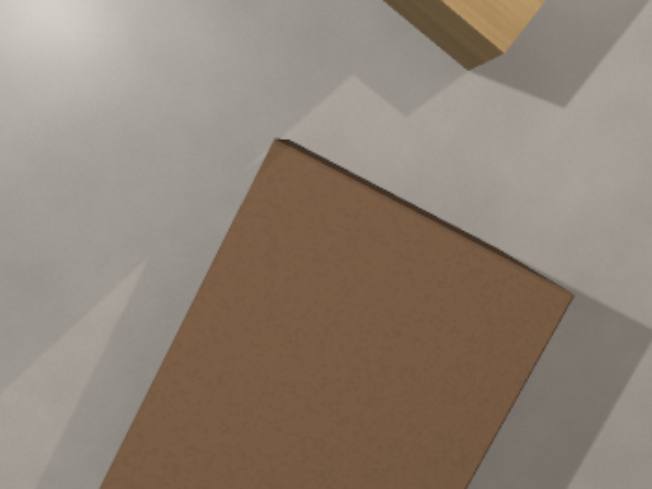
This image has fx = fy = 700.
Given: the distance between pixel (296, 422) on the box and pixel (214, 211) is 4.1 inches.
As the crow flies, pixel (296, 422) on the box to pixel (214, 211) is 4.1 inches.
